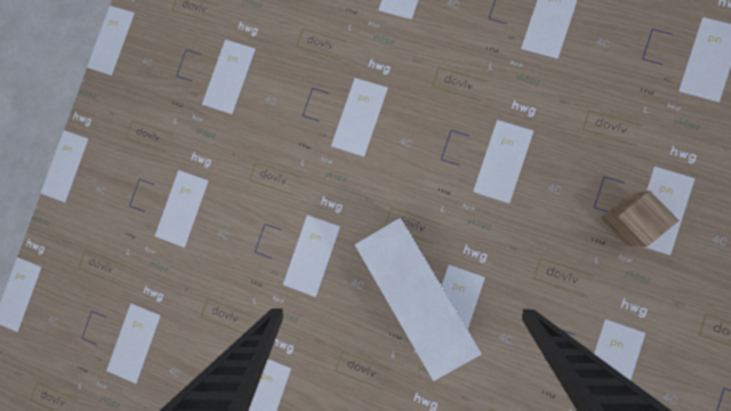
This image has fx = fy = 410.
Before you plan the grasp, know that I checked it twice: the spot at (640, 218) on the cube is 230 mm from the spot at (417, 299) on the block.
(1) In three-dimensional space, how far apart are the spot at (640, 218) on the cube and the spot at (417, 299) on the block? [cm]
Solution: 23 centimetres
